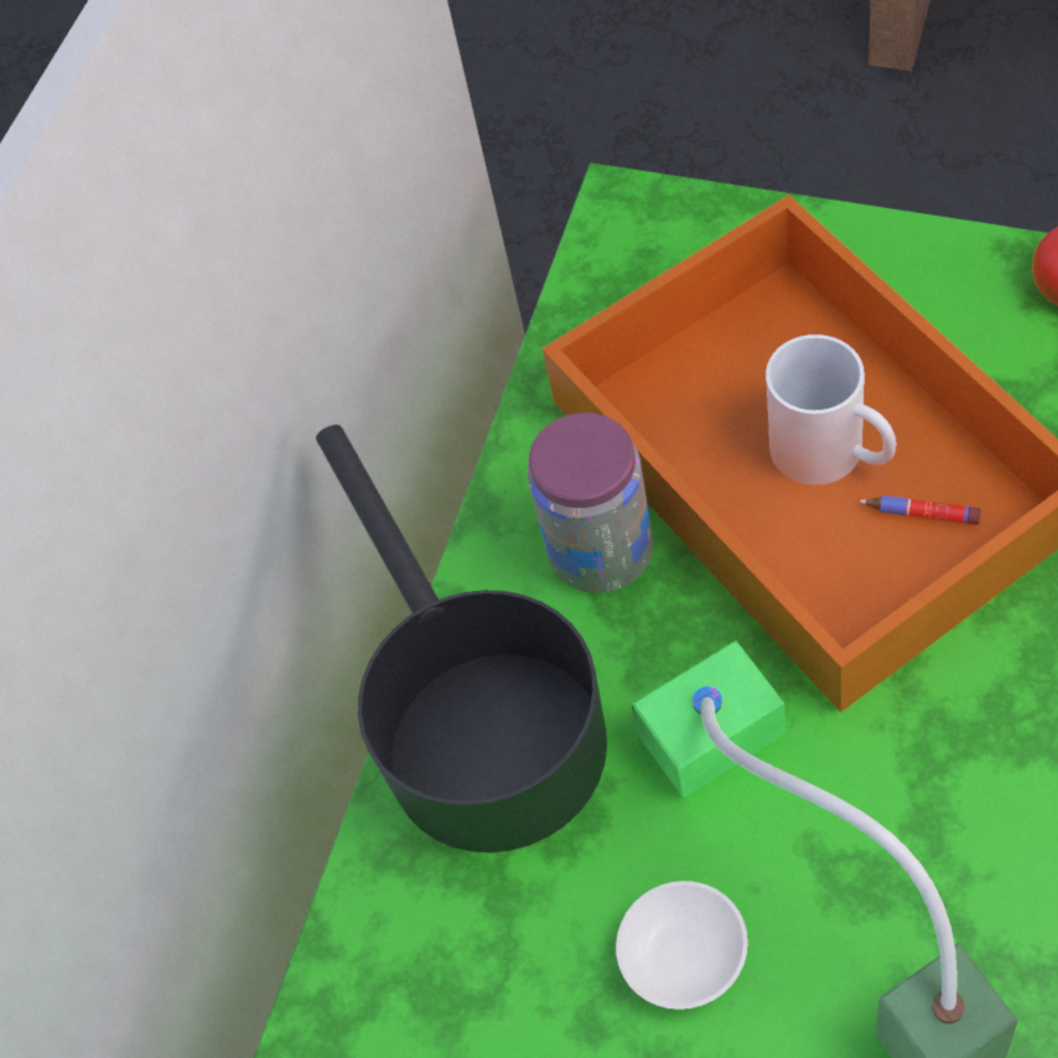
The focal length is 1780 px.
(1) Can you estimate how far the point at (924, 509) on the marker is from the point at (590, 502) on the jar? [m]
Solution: 0.29
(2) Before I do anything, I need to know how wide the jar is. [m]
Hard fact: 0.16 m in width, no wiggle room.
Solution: 0.16
